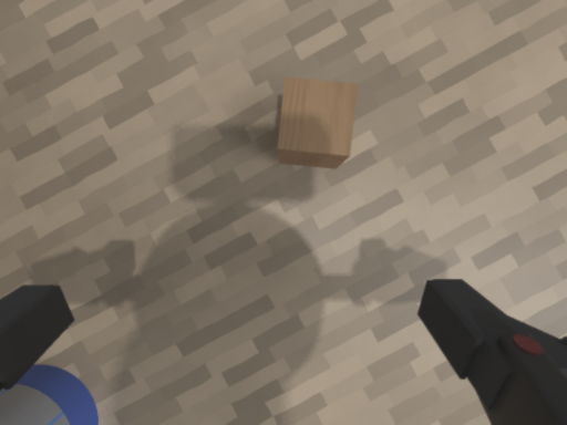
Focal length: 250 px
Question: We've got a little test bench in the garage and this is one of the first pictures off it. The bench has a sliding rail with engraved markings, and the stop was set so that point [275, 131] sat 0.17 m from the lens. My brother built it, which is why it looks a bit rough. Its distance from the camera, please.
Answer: 0.17 m

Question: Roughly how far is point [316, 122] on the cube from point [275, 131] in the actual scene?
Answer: ~0.045 m

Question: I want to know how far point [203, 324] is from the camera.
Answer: ~0.17 m

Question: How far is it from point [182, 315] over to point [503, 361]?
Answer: ~0.166 m

